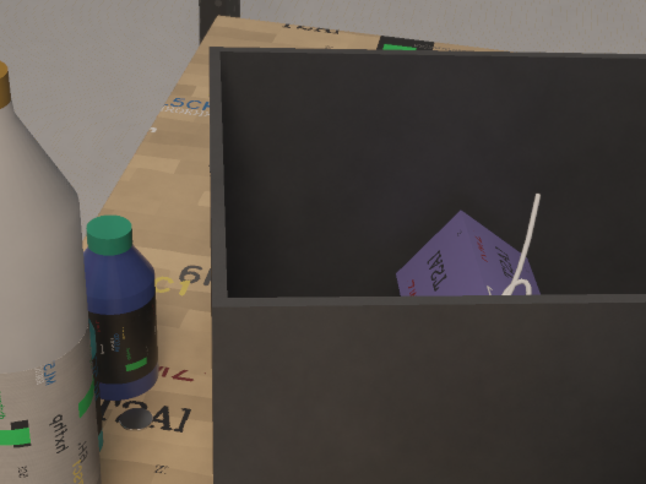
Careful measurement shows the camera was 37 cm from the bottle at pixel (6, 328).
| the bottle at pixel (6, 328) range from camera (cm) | 37 |
